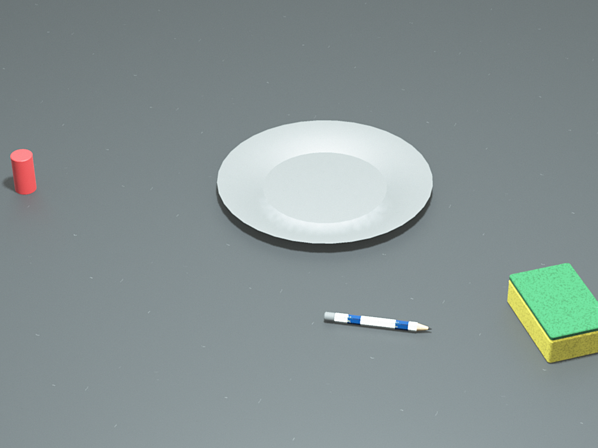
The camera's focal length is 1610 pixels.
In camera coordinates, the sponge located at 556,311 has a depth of 173 cm.
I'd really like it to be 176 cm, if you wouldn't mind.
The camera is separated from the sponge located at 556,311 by 173 cm.
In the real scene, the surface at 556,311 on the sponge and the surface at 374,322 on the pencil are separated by 20 cm, point to point.
